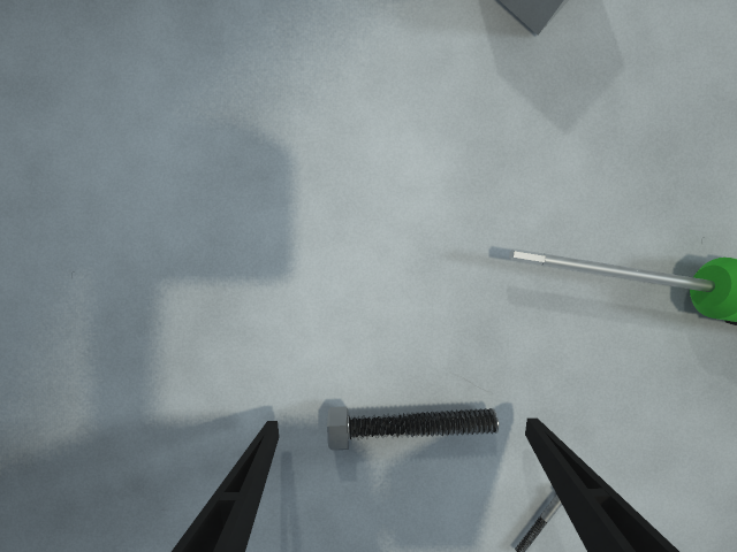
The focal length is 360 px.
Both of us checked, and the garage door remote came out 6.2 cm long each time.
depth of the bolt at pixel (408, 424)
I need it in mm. It's 116 millimeters away.
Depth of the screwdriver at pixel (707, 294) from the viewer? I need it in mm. It's about 113 millimeters away.
